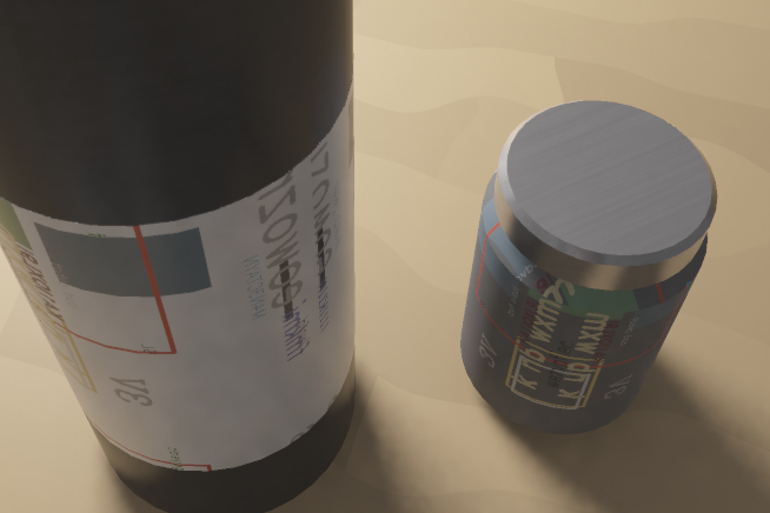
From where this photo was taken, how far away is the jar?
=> 24 cm
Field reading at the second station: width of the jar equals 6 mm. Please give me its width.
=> 6 mm can't be right. It looks like about 6 cm.
